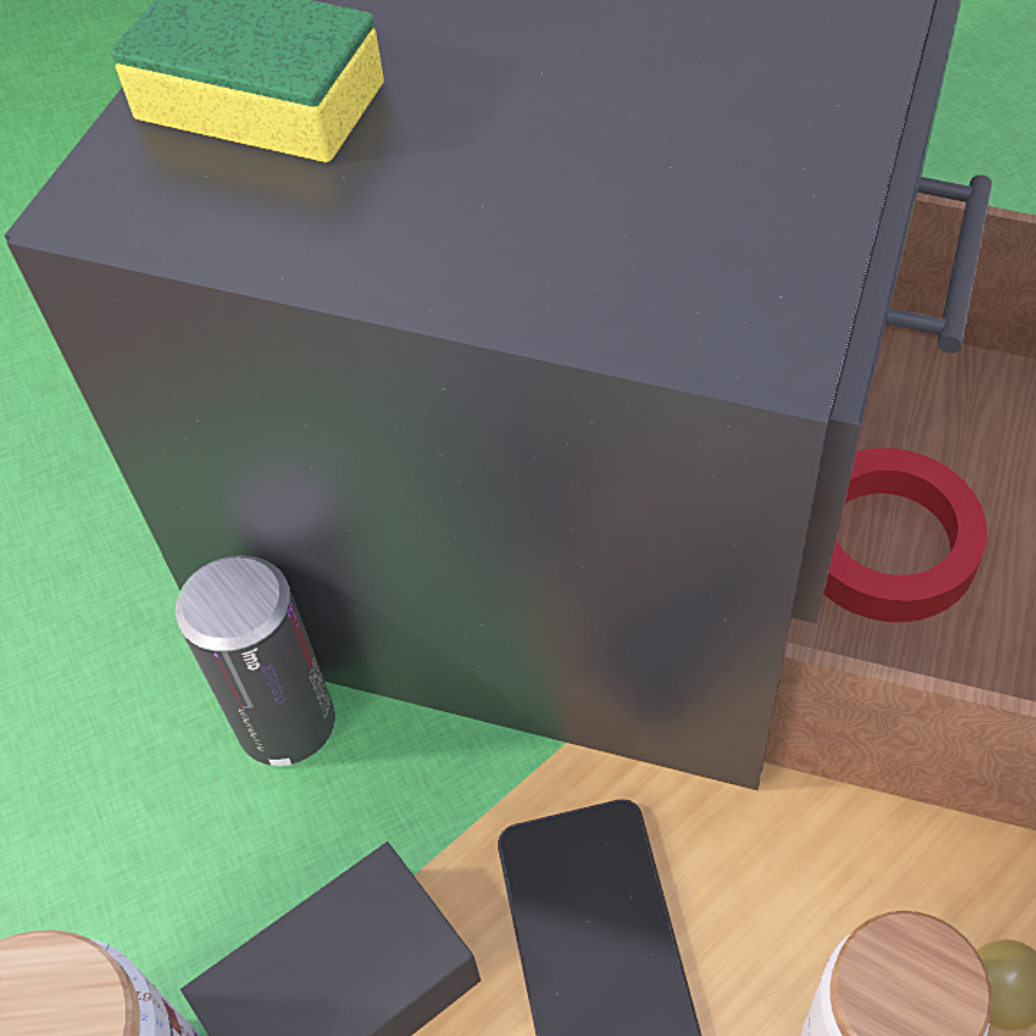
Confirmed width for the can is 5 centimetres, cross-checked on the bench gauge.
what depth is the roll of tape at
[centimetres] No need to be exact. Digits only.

80

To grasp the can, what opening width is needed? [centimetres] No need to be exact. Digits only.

5

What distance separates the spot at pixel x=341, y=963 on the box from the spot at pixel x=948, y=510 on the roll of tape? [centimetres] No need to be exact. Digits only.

41

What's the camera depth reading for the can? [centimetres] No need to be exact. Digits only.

63

